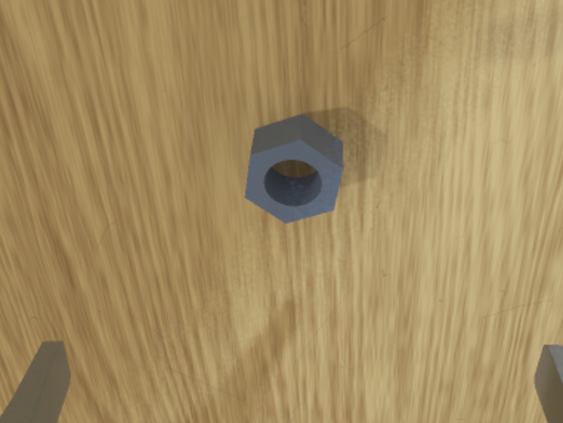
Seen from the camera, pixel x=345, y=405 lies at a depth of 11 inches.
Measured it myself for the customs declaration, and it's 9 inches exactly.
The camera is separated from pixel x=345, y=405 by 9 inches.
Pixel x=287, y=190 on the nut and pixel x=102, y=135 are 2 inches apart.
